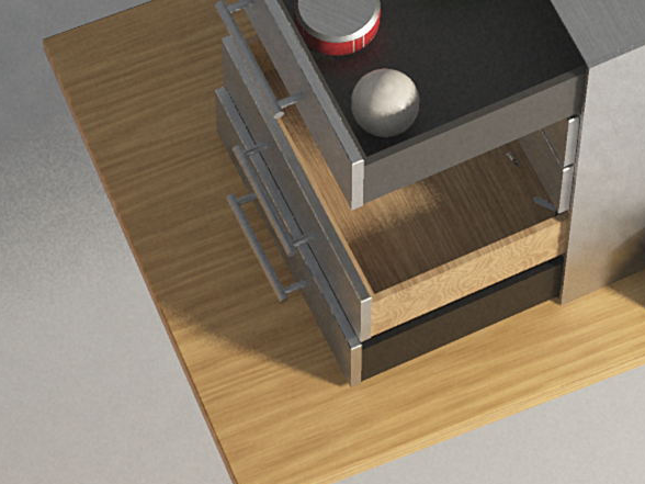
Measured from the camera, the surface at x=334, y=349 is 4.43 metres away.
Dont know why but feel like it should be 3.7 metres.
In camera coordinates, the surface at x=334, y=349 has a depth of 4.43 metres.
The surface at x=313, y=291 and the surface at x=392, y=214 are 0.12 metres apart.
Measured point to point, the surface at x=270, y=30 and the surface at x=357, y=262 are 0.33 metres apart.
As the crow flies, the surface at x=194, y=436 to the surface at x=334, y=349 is 0.9 metres.
